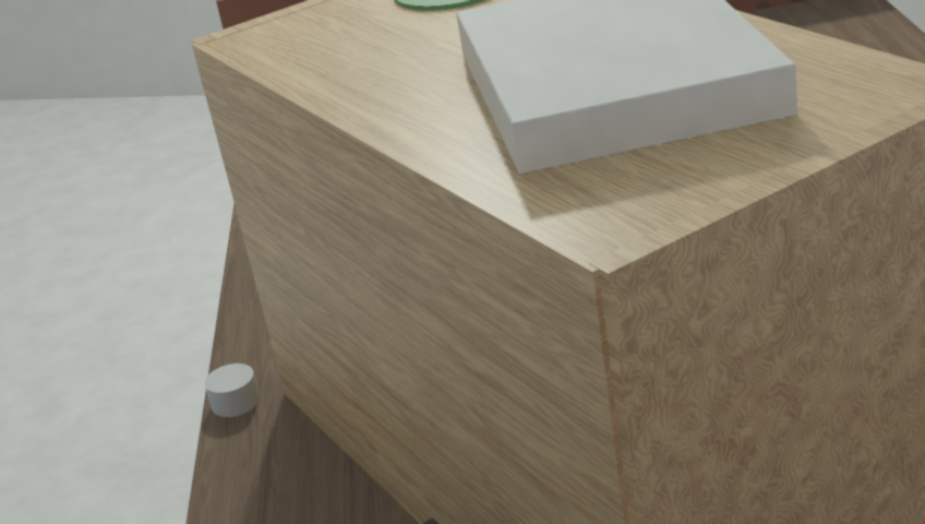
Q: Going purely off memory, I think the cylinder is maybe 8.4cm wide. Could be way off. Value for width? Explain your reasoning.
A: Distance from the camera ≈ 118.0 cm
Edge pixels: (208, 397), (255, 383)
Size in pixels = √((255 - 208)² + (397 - 383)²) = 49 px
Focal length ≈ 1350 px
Actual size = distance from the camera × size in pixels / focal length = 118.0 × 49 / 1350 = 4.3 cm
